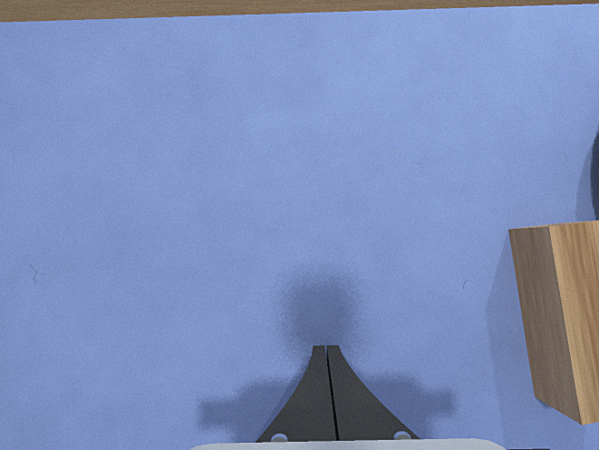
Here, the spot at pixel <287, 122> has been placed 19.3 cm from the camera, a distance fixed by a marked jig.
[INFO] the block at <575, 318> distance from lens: 16.7 cm.
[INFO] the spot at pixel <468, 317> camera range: 19.4 cm.
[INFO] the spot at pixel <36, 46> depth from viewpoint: 18.4 cm.
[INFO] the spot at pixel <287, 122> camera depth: 19.3 cm.
